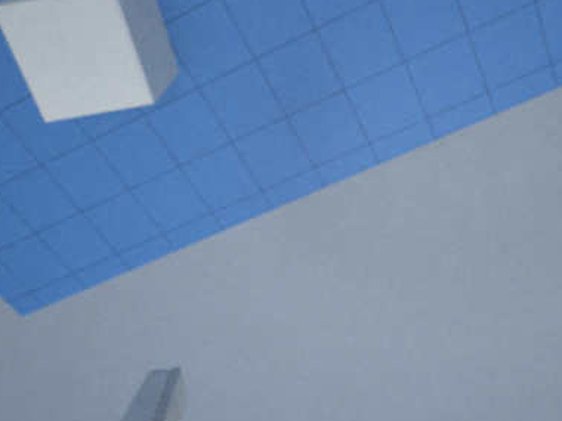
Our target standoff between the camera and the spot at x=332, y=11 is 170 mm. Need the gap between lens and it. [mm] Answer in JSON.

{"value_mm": 208}

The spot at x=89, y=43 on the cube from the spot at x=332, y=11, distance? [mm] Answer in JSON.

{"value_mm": 91}

